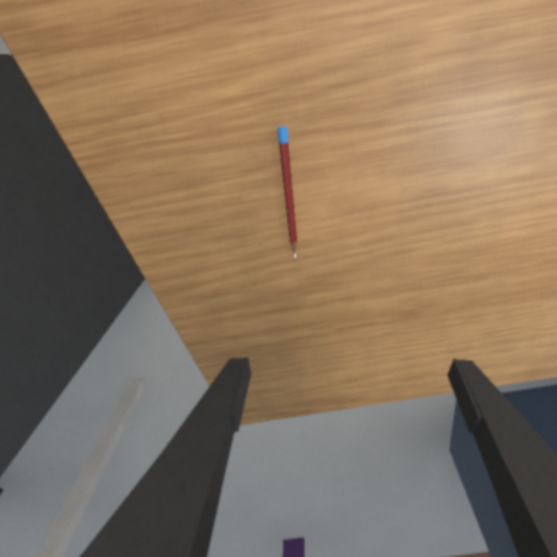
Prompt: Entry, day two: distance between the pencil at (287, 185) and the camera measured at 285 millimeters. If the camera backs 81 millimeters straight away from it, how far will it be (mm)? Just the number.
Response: 366

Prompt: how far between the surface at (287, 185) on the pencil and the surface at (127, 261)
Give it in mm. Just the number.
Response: 842

